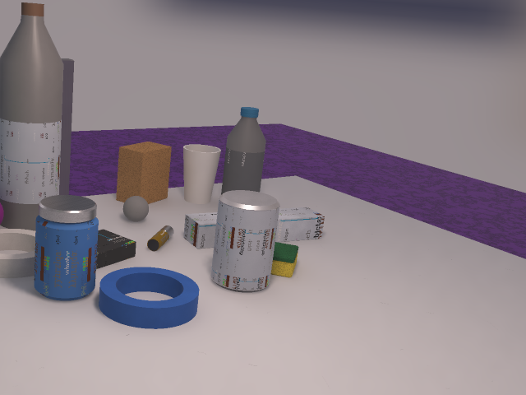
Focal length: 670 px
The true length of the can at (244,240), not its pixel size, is 4.8 inches.
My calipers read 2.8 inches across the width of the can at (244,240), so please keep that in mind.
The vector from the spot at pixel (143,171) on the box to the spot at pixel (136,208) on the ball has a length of 4 inches.
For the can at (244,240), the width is 2.8 inches.
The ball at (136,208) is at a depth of 40.2 inches.
